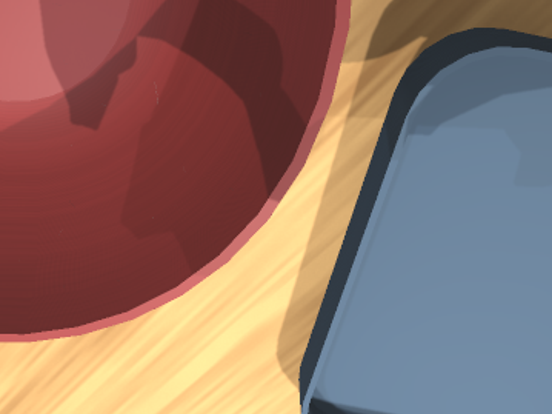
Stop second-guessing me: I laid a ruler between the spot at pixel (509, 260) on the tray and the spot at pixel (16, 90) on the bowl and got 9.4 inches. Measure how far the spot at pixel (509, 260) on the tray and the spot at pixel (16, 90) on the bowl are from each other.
9.4 inches
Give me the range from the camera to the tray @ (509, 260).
about 13 inches
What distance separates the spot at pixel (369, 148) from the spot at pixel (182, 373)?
about 6.4 inches
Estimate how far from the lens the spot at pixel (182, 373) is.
about 14.5 inches
